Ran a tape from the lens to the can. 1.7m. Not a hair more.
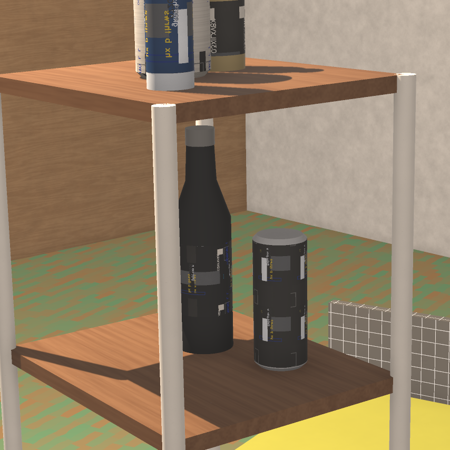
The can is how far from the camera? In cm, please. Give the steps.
Distance from the camera ~ 170.0 cm (from the question)
There's nothing to calculate: the depth is 170.0 cm.
